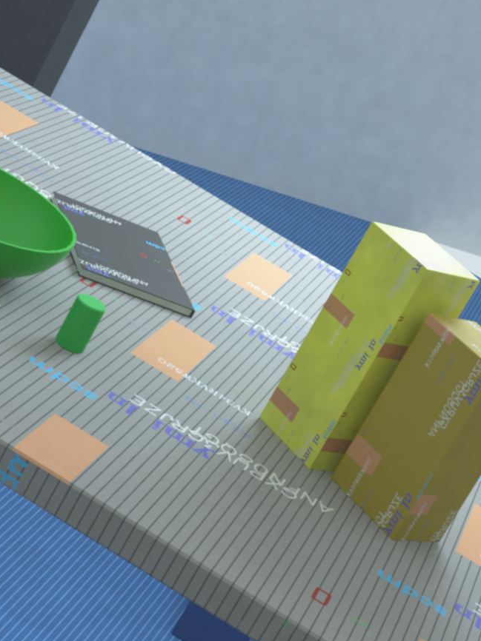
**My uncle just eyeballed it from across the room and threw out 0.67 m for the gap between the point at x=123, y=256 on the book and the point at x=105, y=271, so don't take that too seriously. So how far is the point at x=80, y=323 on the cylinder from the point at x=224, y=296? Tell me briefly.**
They're about 0.35 m apart.

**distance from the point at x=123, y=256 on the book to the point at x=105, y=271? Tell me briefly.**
Roughly 0.06 m.

